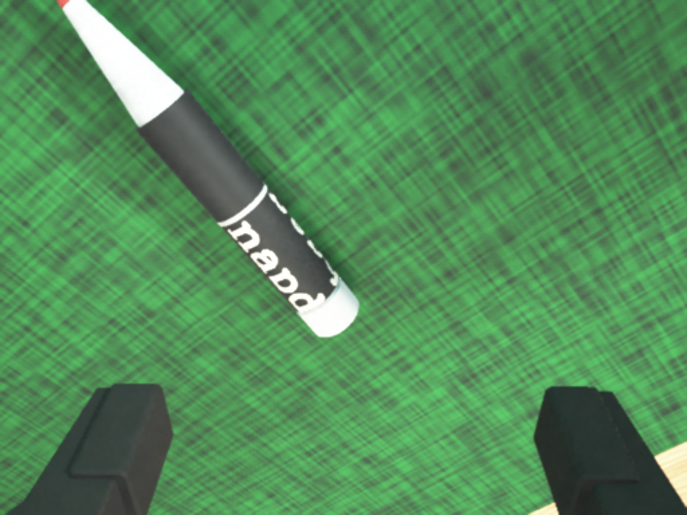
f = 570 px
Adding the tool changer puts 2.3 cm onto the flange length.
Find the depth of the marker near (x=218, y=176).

15.3 cm

